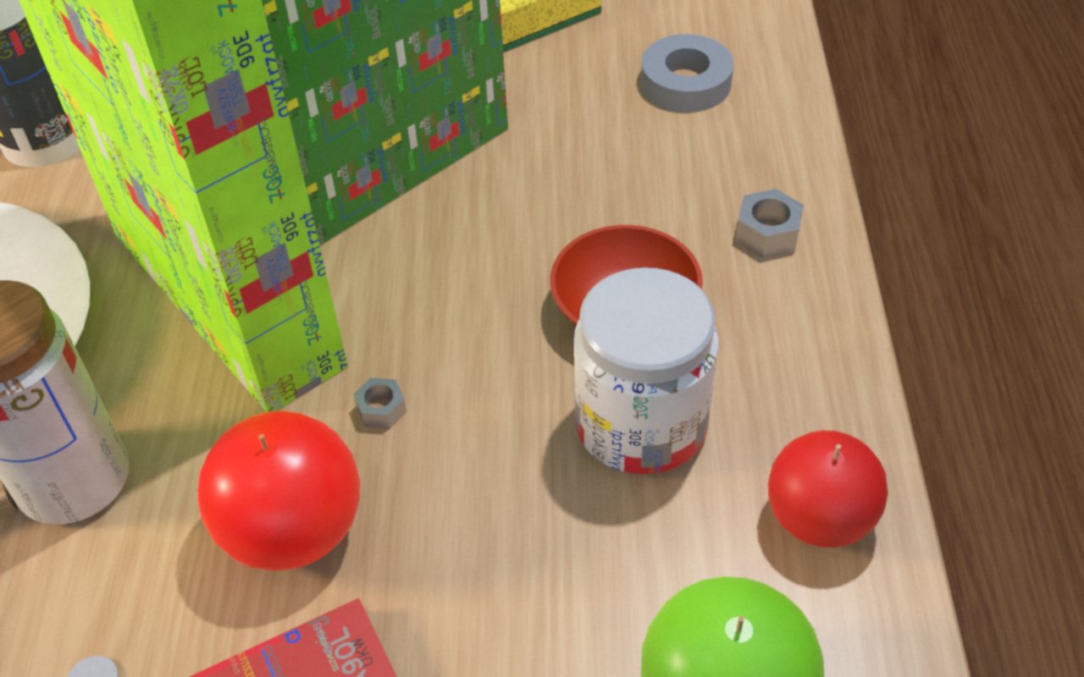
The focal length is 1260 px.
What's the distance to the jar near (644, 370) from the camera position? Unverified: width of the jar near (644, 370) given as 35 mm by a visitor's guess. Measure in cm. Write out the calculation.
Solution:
Real span ≈ 7.3 cm
Opposite edges: (574, 371), (715, 371)
Apparent span = 715 − 574 = 141 px
Depth = focal length × real span ÷ apparent span = 1260 × 7.3 ÷ 141 = 65.2 cm
